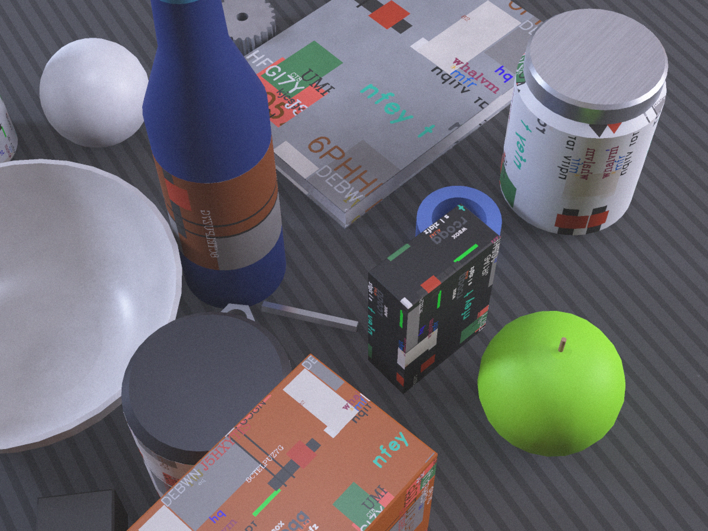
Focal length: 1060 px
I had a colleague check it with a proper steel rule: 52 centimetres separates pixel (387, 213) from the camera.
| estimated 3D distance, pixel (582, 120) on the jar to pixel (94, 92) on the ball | 22.9 centimetres |
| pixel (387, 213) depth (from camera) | 52 centimetres |
